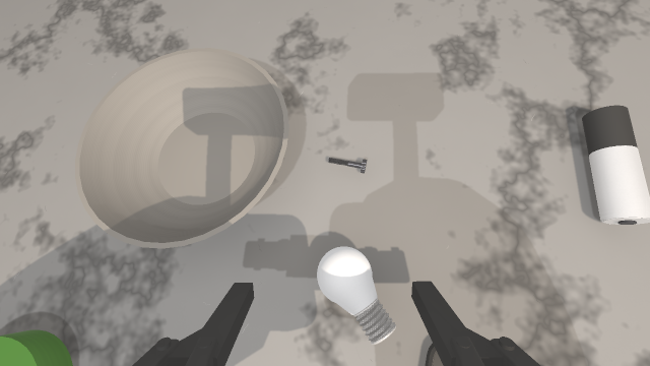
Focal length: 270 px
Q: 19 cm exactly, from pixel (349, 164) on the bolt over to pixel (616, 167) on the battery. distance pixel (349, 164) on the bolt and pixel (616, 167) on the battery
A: 19 cm
